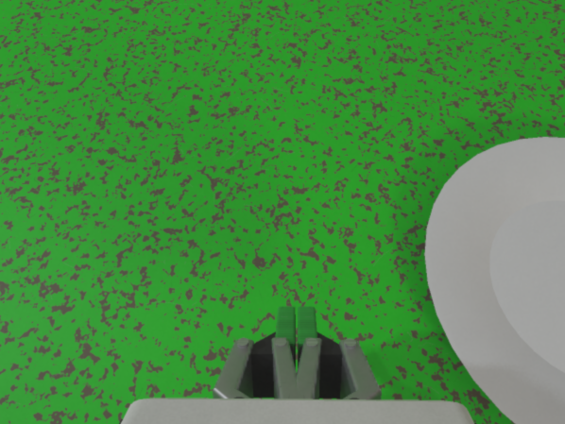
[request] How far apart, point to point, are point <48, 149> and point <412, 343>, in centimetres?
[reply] 27.9
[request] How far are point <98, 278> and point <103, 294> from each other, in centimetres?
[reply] 1.1
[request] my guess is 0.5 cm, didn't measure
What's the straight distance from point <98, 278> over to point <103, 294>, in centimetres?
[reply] 1.1
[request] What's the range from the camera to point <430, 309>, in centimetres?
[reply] 20.8
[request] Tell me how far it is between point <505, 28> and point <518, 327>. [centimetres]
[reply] 26.3
